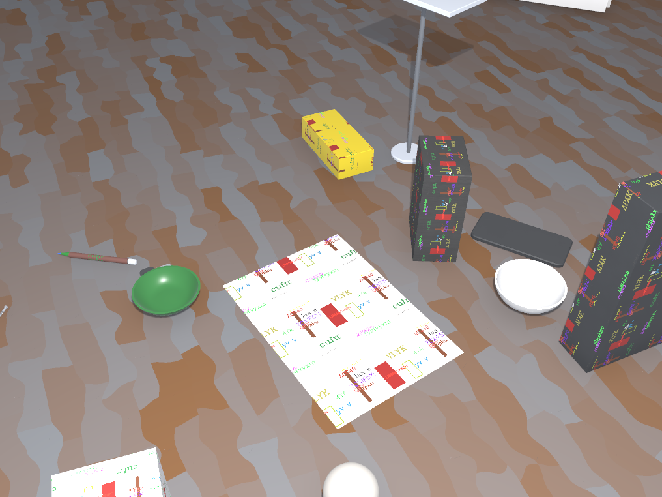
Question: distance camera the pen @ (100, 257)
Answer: 1 m

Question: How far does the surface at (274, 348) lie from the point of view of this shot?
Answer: 0.88 m

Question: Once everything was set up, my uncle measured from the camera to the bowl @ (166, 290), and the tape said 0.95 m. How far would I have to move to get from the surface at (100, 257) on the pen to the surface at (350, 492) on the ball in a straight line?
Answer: 0.55 m

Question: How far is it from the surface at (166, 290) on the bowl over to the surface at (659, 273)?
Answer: 0.66 m

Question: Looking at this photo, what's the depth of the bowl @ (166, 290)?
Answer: 0.95 m

